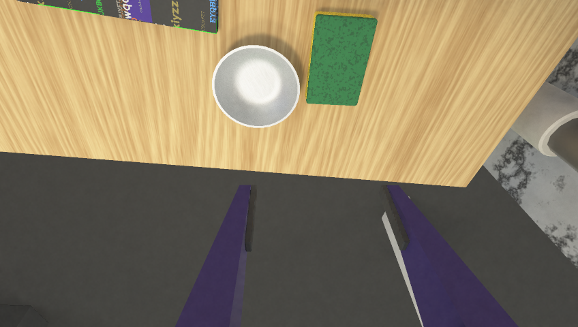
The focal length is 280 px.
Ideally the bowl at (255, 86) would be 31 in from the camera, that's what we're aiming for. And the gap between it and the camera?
15 in
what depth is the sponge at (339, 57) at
13.4 in
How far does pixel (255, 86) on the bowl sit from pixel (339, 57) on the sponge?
4.6 in
